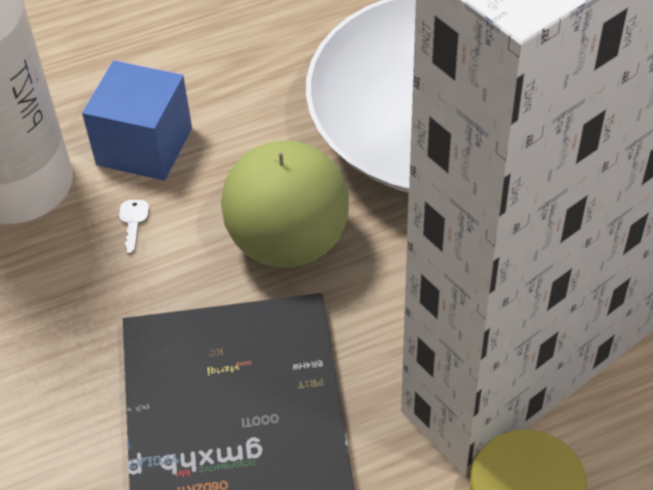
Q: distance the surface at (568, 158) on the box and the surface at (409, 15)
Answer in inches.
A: ~15.5 in
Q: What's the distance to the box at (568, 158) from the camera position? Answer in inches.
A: ~20.5 in
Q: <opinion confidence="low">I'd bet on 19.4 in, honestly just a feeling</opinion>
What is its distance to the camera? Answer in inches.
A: ~20.5 in
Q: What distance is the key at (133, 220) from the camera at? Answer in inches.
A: ~32.1 in
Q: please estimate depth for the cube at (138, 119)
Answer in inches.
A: ~31.7 in
